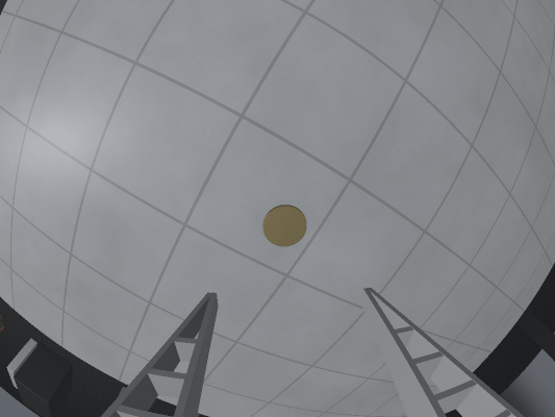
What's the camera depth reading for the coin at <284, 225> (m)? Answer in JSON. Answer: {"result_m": 0.124}
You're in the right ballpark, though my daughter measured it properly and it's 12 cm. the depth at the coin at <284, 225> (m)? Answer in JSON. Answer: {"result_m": 0.12}
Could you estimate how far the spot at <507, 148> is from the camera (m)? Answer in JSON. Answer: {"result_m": 0.12}
